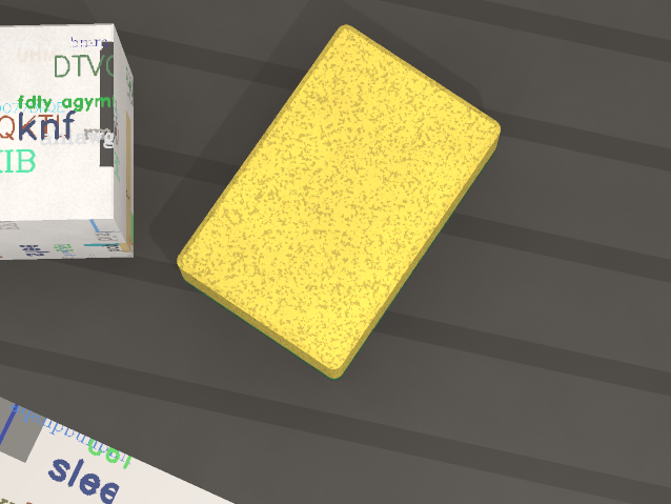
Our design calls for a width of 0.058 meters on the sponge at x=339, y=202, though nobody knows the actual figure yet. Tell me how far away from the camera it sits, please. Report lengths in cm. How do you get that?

Actual size ≈ 7.0 cm
Edge pixels: (256, 144), (422, 257)
Size in the image = √((422 − 256)² + (257 − 144)²) = 201 px
Focal length ≈ 2350 px
Distance = focal length × actual size / size in the image = 2350 × 7.0 / 201 = 81.8 cm
